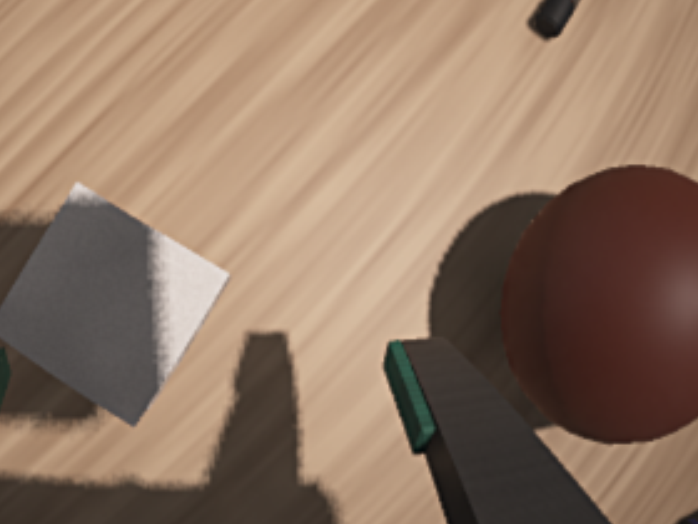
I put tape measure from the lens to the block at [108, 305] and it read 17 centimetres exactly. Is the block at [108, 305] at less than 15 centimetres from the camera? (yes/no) No.
